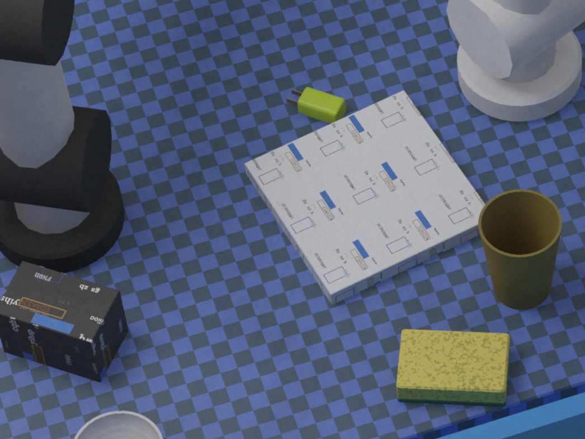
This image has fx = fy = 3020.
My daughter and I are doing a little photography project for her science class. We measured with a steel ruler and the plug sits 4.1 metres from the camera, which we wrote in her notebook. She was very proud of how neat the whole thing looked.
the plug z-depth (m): 4.1
